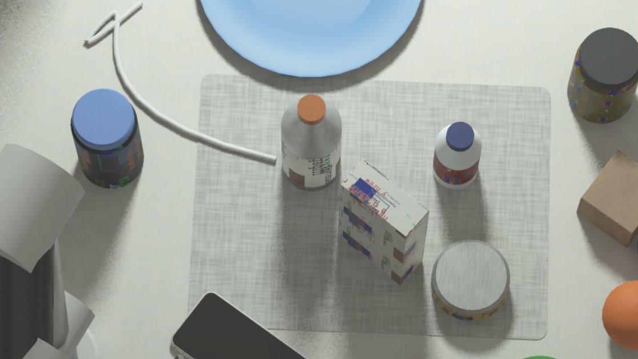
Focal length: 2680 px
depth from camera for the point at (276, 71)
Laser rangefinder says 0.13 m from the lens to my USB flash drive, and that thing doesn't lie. around 2.99 m
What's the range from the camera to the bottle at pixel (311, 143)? around 2.83 m
